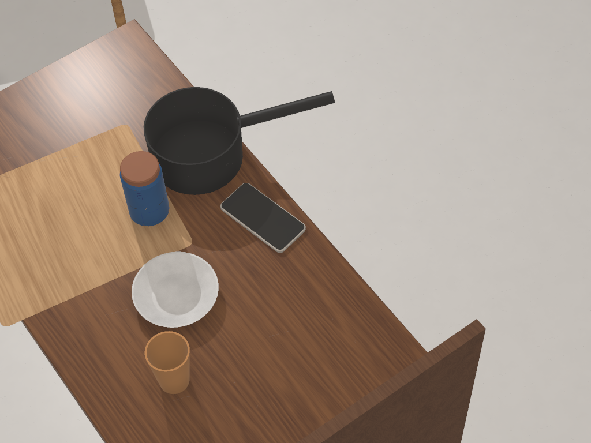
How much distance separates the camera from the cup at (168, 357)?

2 meters.

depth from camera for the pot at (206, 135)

The depth is 2.27 meters.

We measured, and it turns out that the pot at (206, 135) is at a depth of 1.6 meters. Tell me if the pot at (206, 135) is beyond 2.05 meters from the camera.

No

